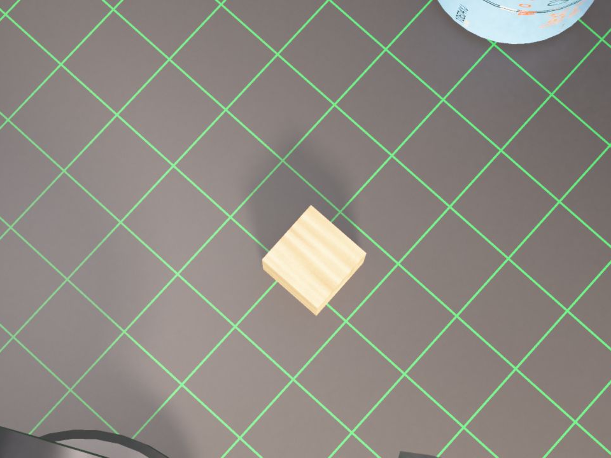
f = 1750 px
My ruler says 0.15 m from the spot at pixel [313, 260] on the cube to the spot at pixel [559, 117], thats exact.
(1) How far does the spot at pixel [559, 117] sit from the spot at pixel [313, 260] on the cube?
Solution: According to the information above, 0.15 m.
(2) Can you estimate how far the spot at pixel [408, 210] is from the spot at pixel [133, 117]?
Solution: It comes to 0.146 m.
